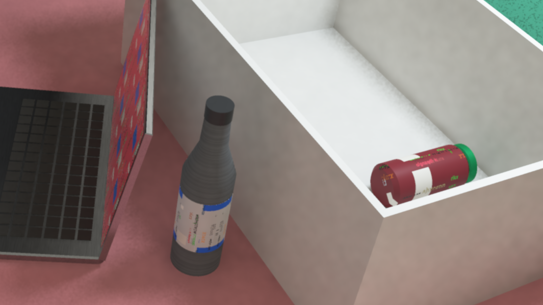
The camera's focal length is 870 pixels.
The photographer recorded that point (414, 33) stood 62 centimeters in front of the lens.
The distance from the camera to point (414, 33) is 62 centimeters.
